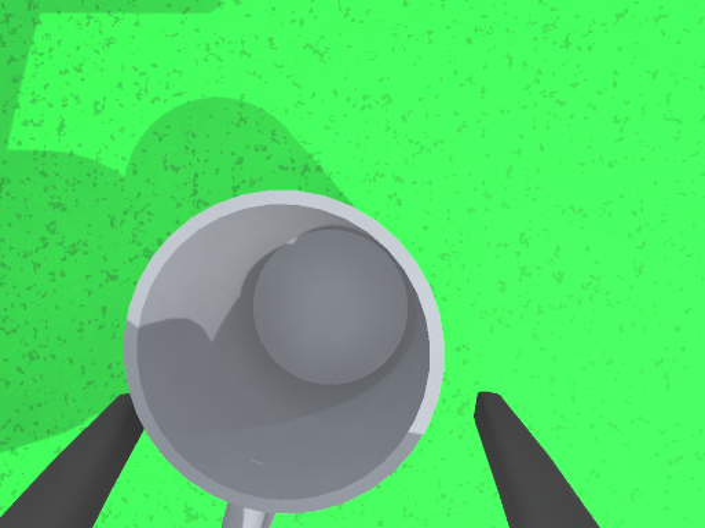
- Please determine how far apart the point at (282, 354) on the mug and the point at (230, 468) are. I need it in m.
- Straight line: 0.083m.
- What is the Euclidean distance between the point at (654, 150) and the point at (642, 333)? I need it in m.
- It's about 0.073m.
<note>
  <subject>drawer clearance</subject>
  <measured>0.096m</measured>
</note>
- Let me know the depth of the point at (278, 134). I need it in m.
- Approximately 0.192m.
